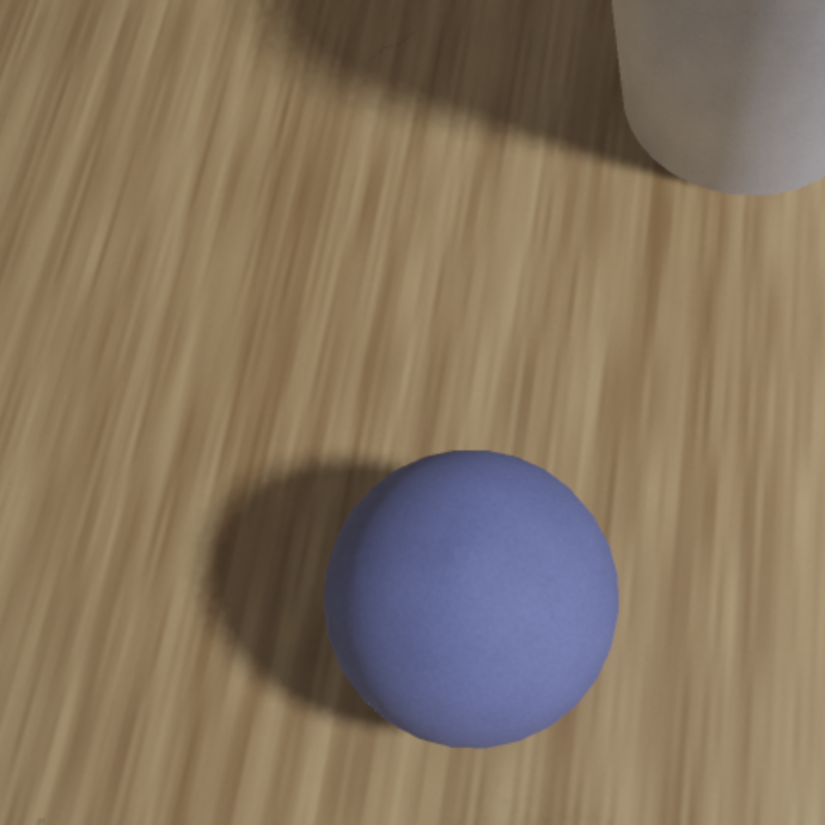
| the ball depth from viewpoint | 20.2 centimeters |
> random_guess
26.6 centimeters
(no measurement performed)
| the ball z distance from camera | 20.2 centimeters |
